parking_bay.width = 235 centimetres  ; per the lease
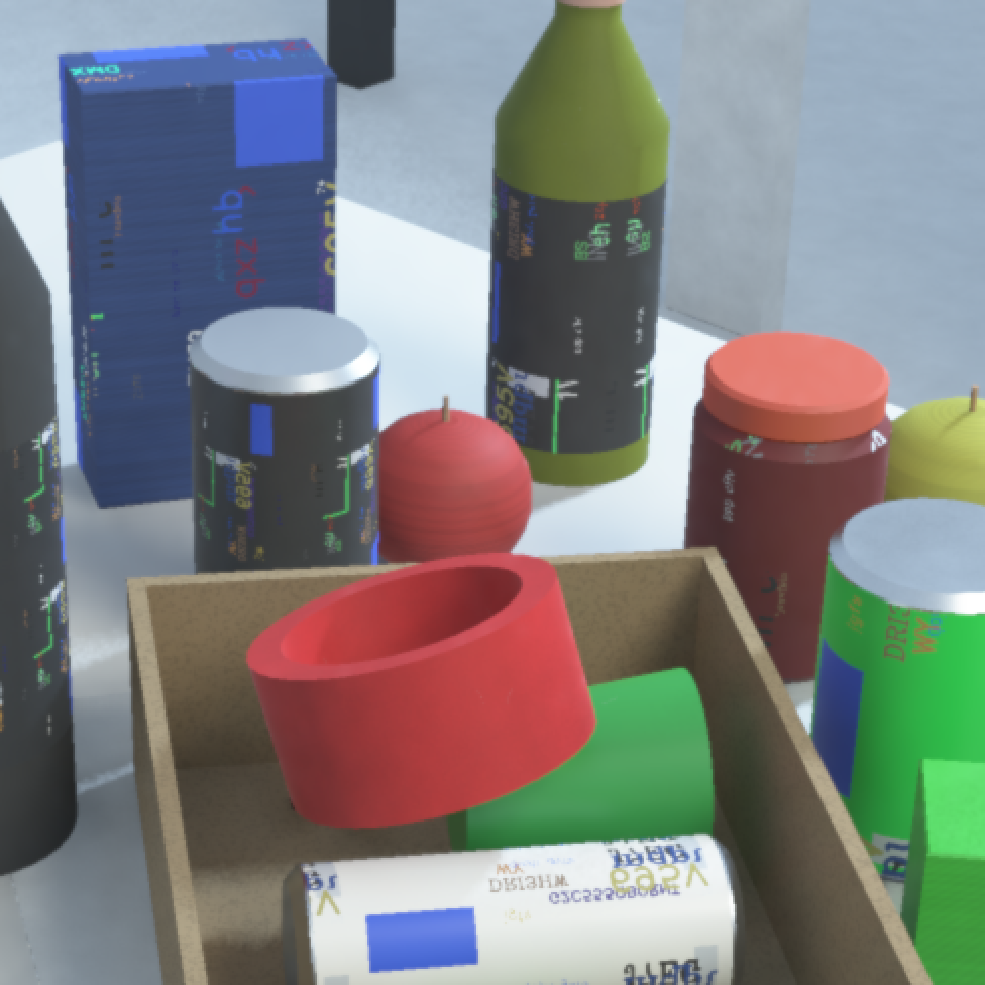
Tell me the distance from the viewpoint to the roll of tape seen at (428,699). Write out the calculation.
Physical size ~ 9.5 cm
Opposite edges: (270, 735), (577, 647)
Apparent size = sqrt((577 - 270)**2 + (735 - 647)**2) = 319 px
Focal length ~ 2960 px
Distance from the camera = focal length * physical size / apparent size = 2960 * 9.5 / 319 = 88.2 cm
